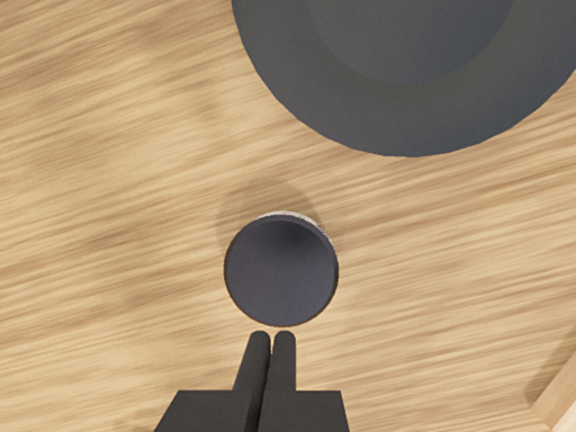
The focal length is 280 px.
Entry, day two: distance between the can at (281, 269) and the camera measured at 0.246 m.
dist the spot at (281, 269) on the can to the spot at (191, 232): 0.109 m
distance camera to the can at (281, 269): 0.246 m
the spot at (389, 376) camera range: 0.295 m
